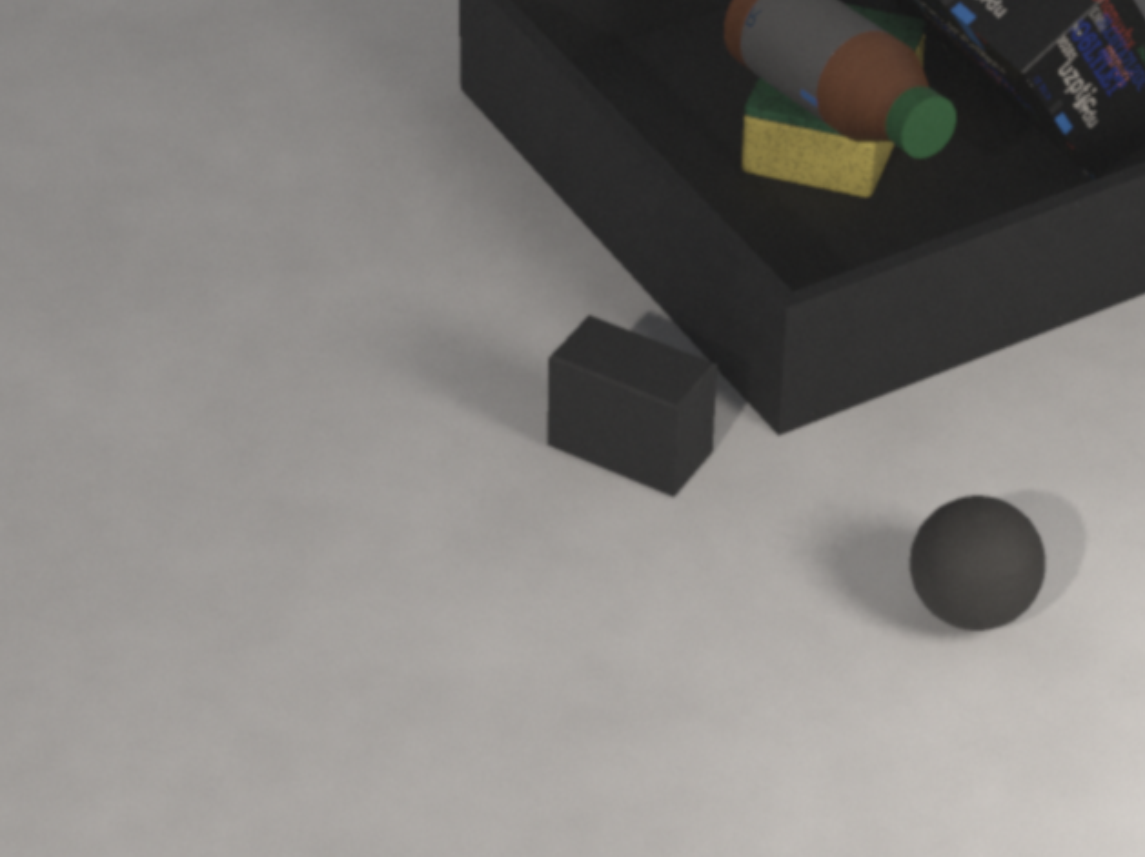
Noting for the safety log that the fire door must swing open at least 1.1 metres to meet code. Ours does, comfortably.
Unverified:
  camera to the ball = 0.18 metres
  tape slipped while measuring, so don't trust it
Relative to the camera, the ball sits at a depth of 1.33 metres.
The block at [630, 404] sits 1.41 metres from the camera.
